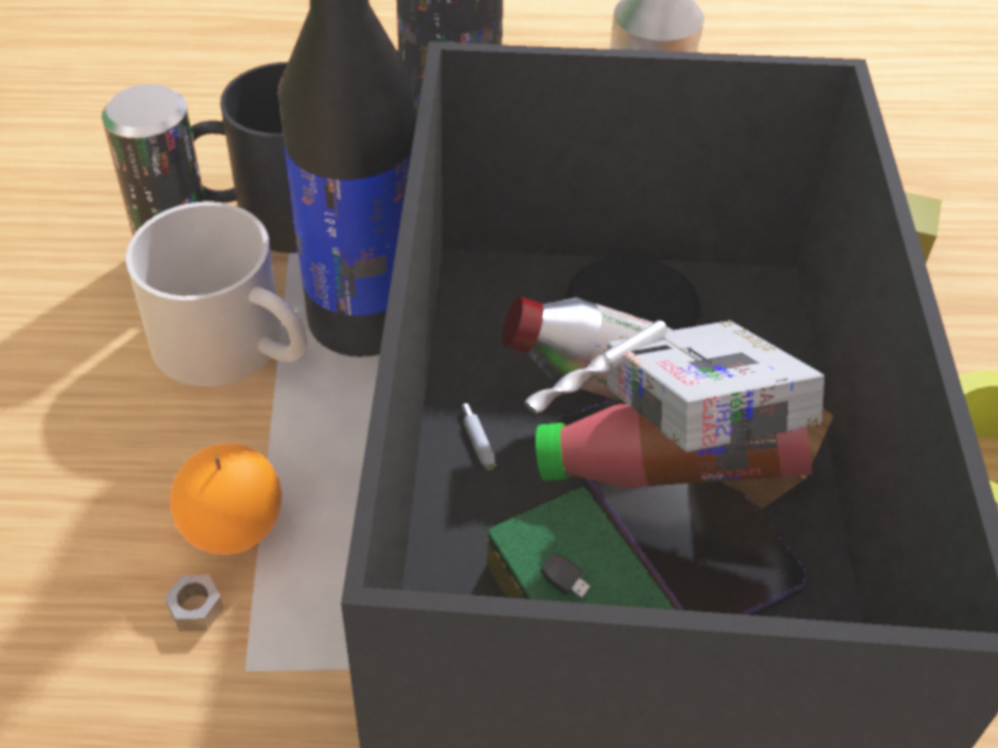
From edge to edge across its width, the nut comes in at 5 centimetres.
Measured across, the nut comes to 5 centimetres.
